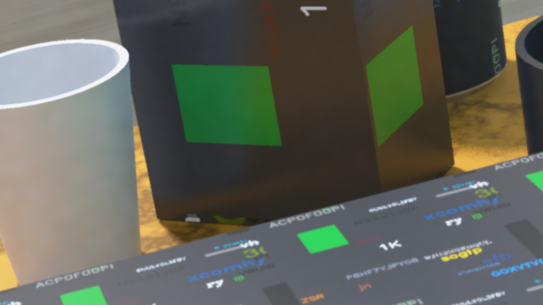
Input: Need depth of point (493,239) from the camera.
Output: 19.6 in
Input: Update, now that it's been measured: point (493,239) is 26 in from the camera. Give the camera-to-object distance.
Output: 26 in
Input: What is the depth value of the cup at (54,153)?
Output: 33.5 in
